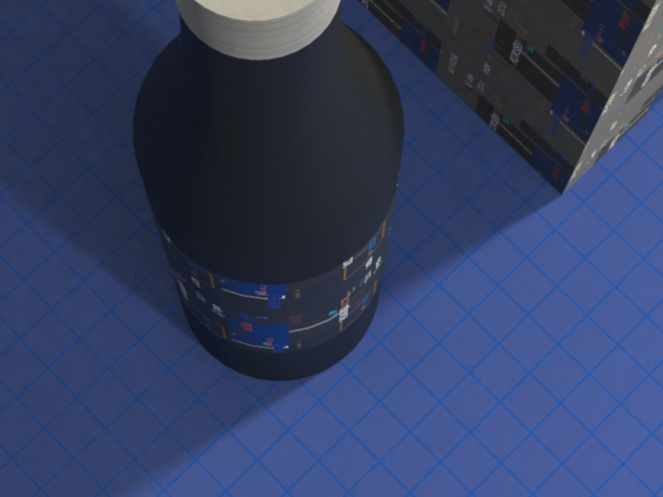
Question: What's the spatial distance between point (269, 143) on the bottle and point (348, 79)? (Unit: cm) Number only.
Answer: 2.1

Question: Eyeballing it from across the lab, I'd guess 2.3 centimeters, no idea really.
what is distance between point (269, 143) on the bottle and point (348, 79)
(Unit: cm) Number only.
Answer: 2.1

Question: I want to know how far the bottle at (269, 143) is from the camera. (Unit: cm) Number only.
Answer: 32.5

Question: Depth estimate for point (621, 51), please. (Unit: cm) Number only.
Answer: 40

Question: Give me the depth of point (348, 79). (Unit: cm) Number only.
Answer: 33

